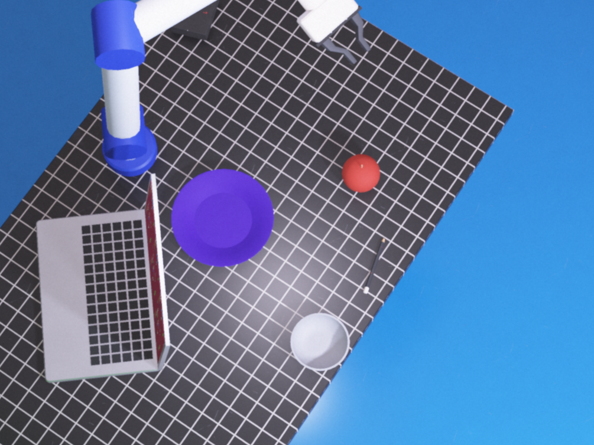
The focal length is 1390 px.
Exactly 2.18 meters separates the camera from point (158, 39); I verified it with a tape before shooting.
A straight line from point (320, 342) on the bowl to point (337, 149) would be 0.3 meters long.
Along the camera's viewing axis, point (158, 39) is 2.18 meters out.
